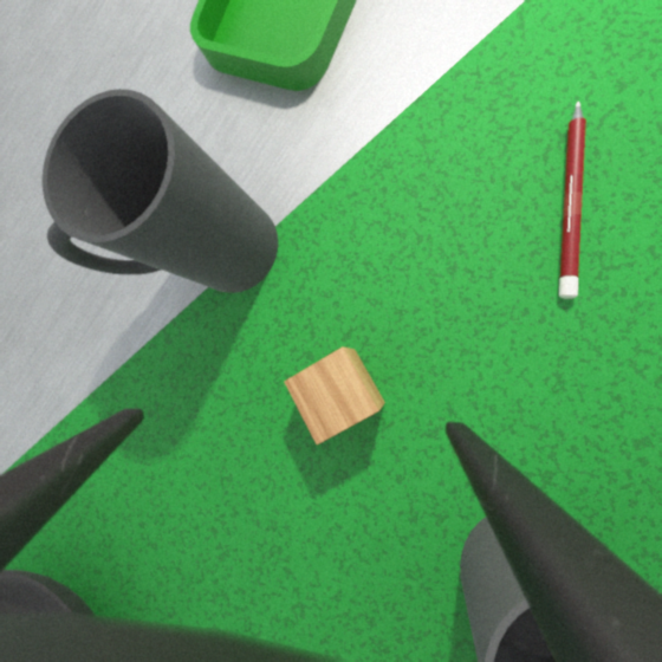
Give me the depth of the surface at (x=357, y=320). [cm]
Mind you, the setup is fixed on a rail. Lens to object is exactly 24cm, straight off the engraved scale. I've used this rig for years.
24cm.
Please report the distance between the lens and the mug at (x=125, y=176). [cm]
About 19.9cm.
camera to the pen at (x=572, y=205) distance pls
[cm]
About 20.8cm.
